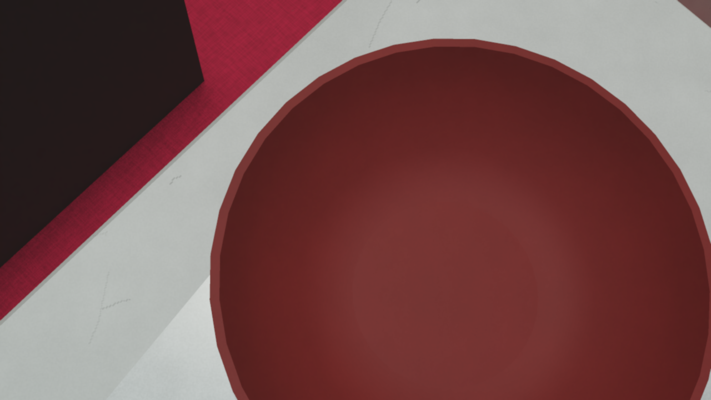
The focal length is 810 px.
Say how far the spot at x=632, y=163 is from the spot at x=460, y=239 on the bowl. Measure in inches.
2.6 inches
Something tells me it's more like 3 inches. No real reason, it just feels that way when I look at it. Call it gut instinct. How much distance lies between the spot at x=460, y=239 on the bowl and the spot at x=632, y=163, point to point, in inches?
2.6 inches
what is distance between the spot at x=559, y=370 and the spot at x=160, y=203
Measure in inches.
6.2 inches
